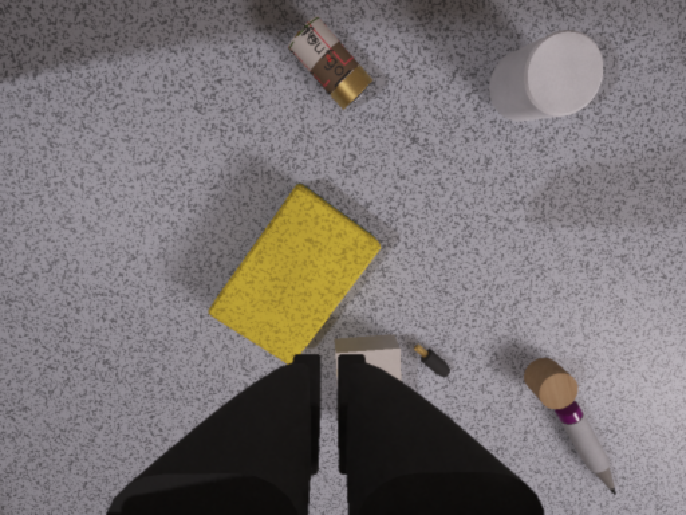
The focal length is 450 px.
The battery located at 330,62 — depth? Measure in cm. Around 26.9 cm.
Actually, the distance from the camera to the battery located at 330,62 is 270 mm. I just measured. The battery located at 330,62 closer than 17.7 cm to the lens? No.
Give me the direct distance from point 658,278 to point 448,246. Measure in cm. It comes to 16.5 cm.
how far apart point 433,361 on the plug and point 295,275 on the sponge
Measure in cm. I get 12.4 cm.
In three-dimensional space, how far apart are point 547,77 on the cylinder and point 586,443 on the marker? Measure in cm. It comes to 27.5 cm.
